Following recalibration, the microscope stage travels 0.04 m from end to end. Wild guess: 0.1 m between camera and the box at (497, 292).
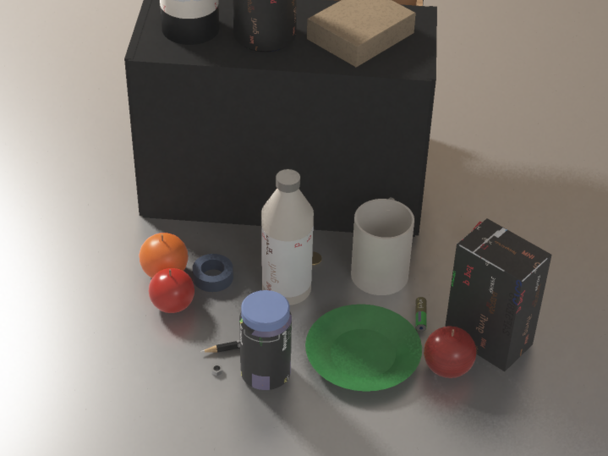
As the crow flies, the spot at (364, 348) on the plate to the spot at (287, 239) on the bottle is 0.17 m.
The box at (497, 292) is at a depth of 1.53 m.
